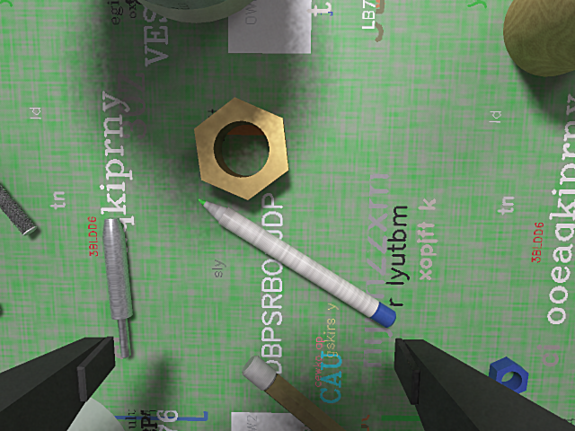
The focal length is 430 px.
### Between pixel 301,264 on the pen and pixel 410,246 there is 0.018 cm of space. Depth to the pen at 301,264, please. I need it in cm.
I'd estimate 16.8 cm.

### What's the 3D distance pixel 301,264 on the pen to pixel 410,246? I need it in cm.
About 4.6 cm, going by the photo. Is 0.018 cm a typo?

